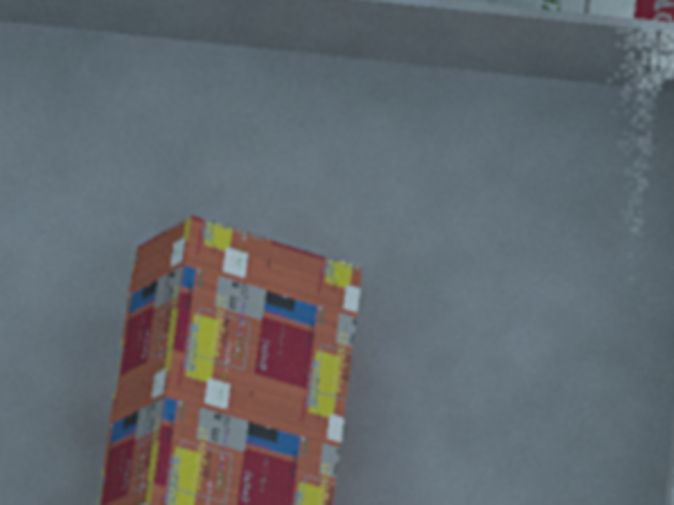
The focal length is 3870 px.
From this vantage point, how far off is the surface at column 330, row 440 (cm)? 183 cm
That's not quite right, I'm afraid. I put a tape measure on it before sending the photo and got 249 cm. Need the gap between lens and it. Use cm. 249 cm
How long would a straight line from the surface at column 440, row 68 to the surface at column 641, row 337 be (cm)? 24 cm
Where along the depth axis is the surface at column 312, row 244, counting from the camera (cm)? 262 cm
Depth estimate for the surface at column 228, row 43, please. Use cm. 267 cm
